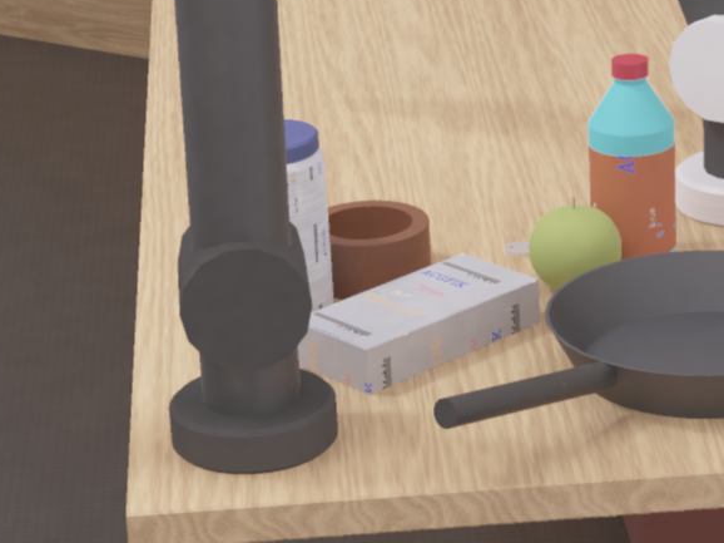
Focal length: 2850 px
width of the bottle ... 0.07m
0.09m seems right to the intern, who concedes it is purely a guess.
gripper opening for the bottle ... 0.07m
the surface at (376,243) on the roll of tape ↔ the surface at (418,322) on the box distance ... 0.15m
